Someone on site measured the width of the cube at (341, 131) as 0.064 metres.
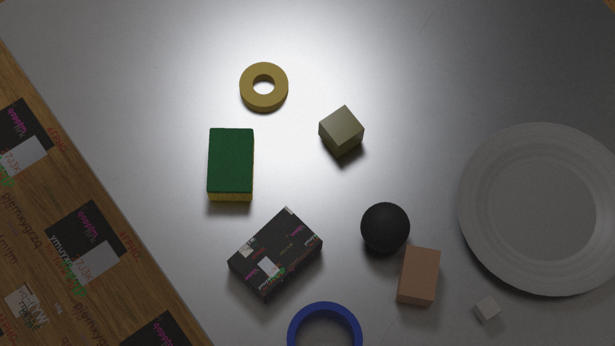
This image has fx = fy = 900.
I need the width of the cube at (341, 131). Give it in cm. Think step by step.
True span = 6.4 cm (as stated)
No estimate is needed, so the answer is 6.4 cm.
